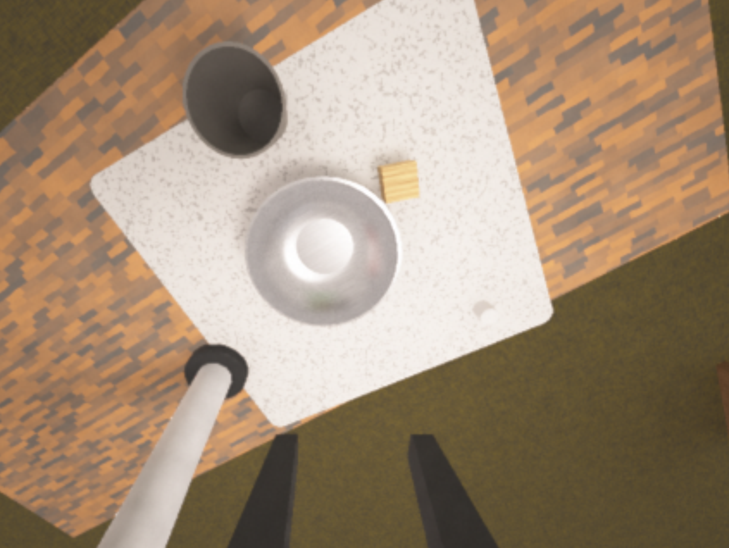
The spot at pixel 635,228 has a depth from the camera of 0.457m.
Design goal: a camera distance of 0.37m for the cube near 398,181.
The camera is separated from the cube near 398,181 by 0.365m.
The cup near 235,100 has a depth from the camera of 0.338m.
